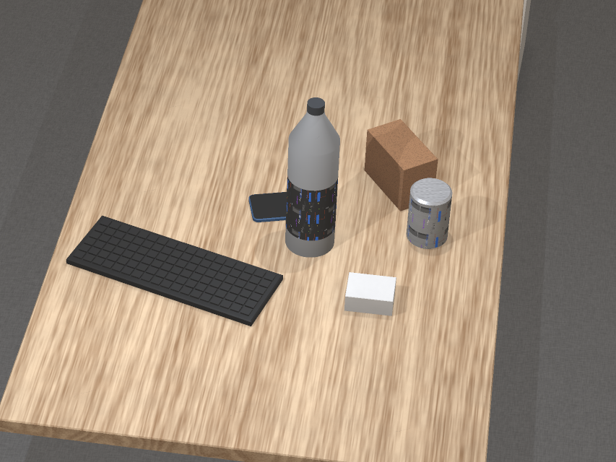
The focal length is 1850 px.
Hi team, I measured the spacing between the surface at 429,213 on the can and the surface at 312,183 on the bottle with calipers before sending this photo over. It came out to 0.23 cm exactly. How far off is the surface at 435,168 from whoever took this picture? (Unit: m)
around 3.35 m
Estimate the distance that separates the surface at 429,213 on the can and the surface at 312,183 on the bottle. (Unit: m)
About 0.23 m, going by the photo. Is 0.23 cm a typo?
